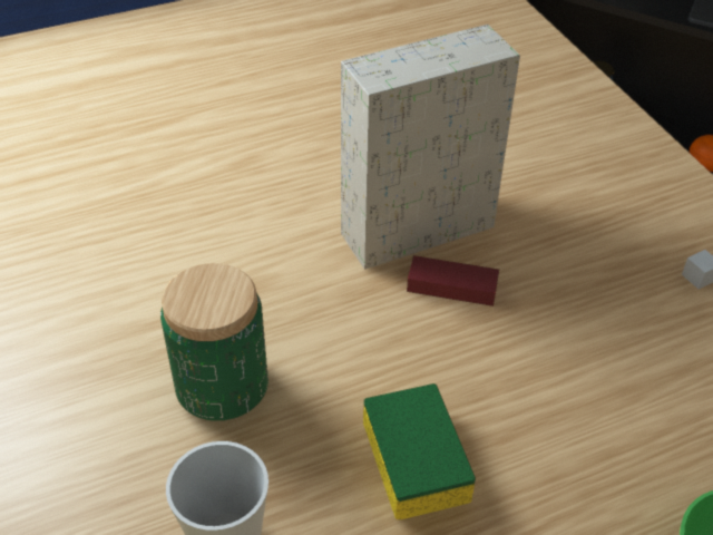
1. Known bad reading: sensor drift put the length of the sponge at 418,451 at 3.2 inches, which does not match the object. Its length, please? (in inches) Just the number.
4.3
